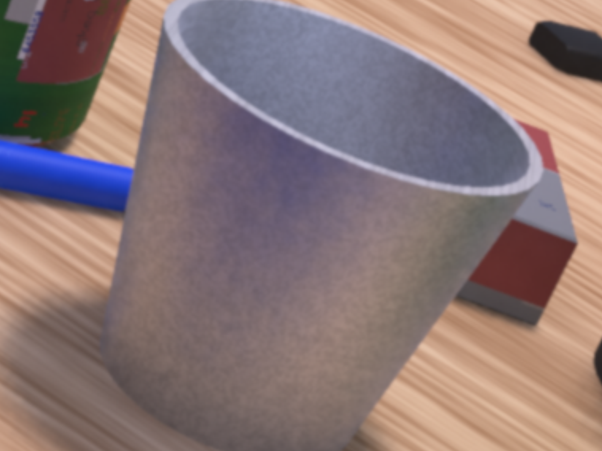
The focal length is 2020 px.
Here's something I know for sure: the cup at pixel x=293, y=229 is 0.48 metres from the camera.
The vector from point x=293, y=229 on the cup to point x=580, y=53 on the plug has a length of 0.49 metres.
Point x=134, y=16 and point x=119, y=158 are 0.14 metres apart.
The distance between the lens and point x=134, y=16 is 0.78 metres.
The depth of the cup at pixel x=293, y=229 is 0.48 metres.
